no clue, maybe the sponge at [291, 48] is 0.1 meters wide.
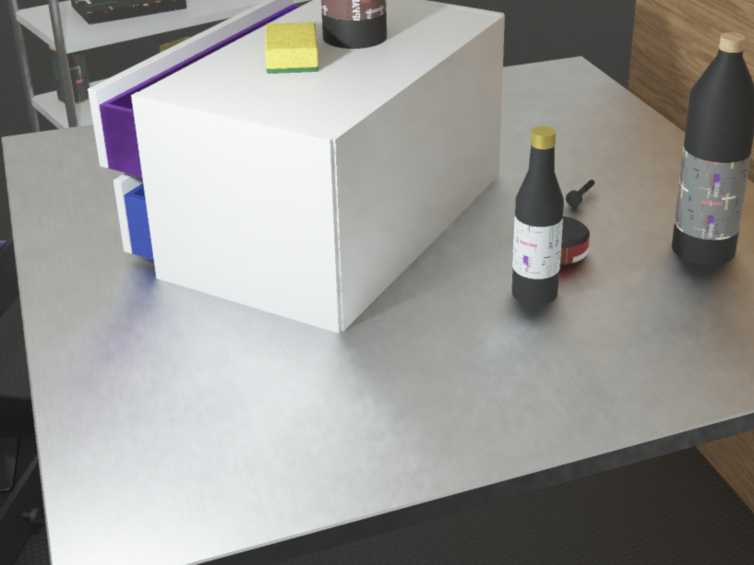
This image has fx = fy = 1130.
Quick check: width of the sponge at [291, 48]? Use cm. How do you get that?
Distance from the camera: about 141.8 cm
Opposite edges: (265, 48), (316, 46)
Size in the image = sqrt((316 - 265)^2 + (48 - 46)^2) = 51 px
True size = distance from the camera * size in the image / focal length = 141.8 * 51 / 1130 = 6.4 cm
